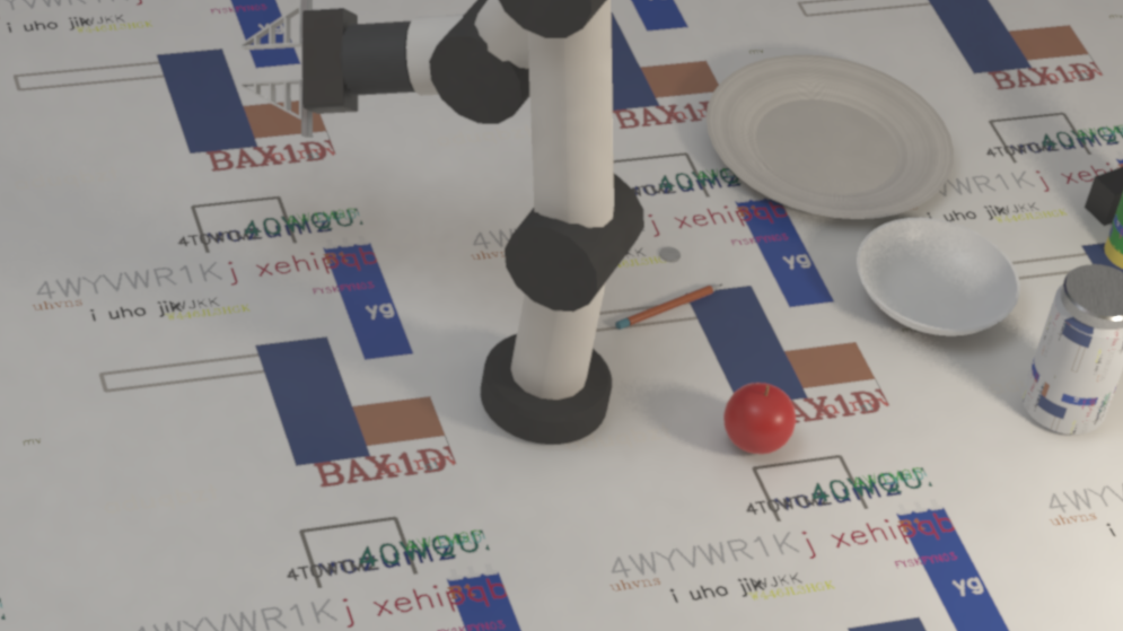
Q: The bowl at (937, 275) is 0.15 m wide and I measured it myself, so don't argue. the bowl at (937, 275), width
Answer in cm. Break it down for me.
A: Real size ≈ 15.0 cm (as stated)
So the width is 15.0 cm.
